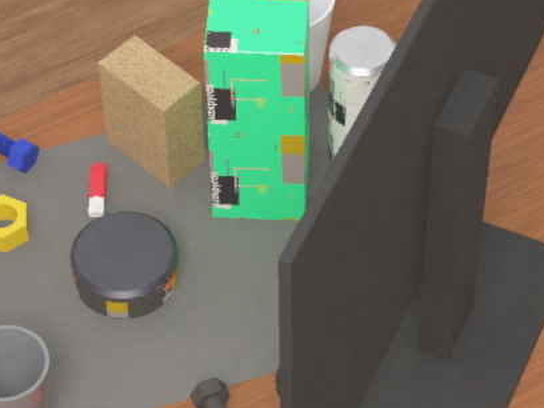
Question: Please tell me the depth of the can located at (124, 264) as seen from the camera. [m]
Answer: 1.62 m

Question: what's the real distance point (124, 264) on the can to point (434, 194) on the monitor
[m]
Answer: 0.29 m

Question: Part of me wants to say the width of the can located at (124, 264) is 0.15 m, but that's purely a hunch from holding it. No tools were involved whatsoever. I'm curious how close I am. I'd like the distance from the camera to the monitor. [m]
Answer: 1.44 m

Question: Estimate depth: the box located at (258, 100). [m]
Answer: 1.57 m

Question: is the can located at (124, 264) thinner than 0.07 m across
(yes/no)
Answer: no

